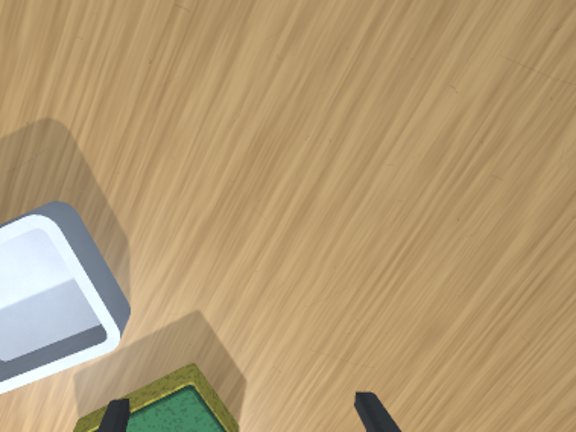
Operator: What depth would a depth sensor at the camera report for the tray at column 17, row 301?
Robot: 9.8 inches from the camera.
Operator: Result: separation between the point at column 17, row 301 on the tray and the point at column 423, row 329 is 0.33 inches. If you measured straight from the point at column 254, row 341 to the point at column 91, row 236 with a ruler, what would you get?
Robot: Around 5.1 inches, point to point.
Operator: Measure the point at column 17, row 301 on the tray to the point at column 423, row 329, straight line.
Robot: 0.33 inches can't be right. It looks like about 10.7 inches.
